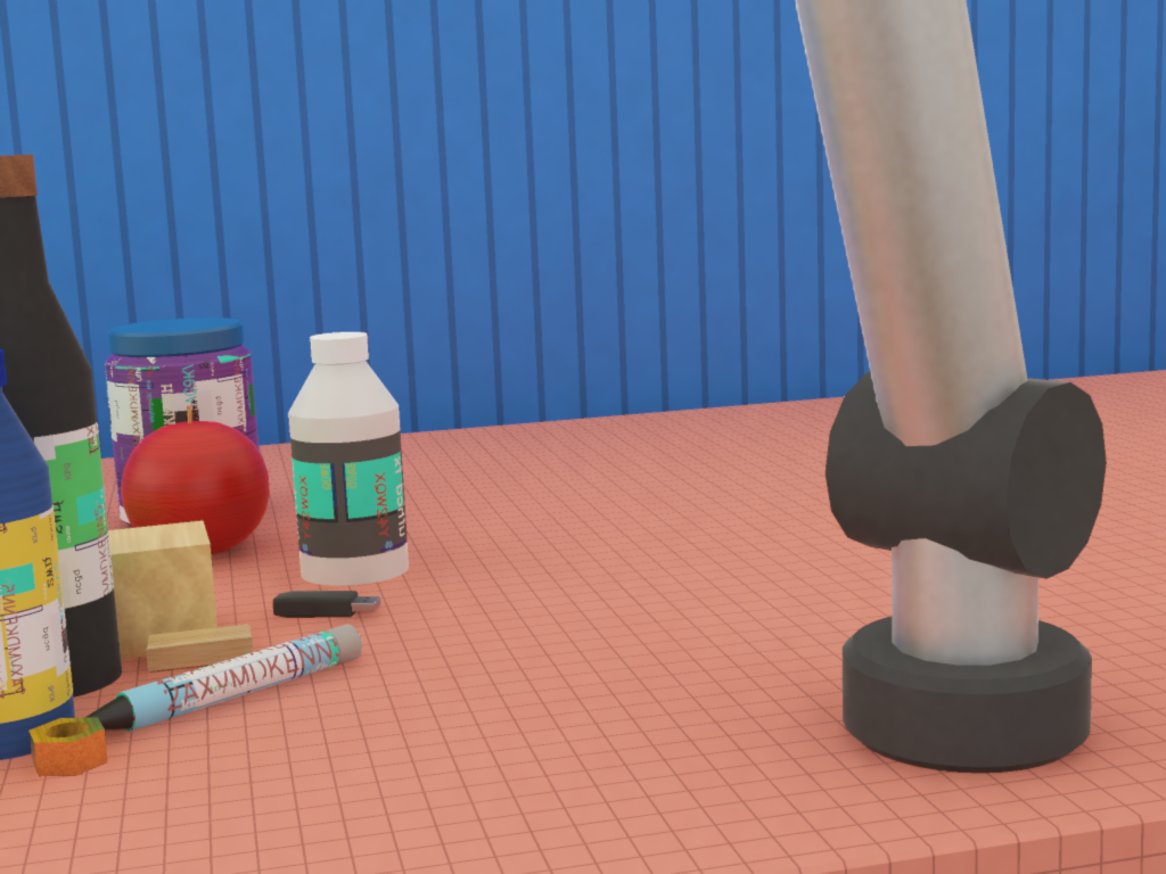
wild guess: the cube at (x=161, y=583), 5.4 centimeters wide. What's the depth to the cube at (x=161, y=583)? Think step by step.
Real size ~ 4.4 cm
Opposite edges: (115, 594), (213, 584)
Apparent size = sqrt((213 - 115)**2 + (594 - 584)**2) = 99 px
Focal length ~ 1590 px
Distance from the camera = focal length * real size / apparent size = 1590 * 4.4 / 99 = 70.7 cm
